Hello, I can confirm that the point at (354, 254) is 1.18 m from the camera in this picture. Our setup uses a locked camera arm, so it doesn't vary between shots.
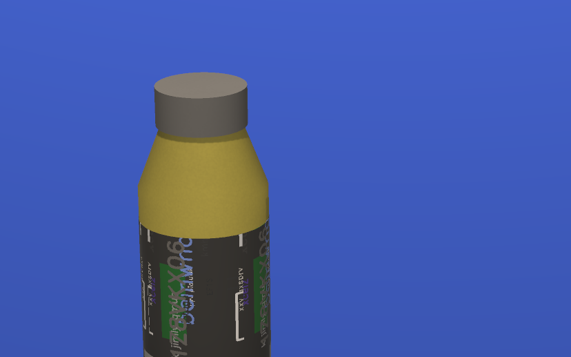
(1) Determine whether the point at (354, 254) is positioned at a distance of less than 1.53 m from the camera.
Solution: yes
